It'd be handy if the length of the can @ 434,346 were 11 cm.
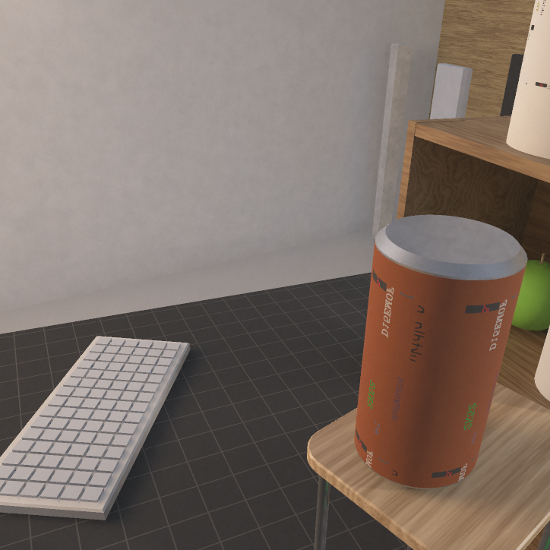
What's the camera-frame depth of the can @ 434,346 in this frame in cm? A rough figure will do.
24 cm
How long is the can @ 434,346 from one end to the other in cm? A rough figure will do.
13 cm
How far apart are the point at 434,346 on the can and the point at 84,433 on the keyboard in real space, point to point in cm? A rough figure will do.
50 cm
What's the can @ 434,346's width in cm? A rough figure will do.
6 cm
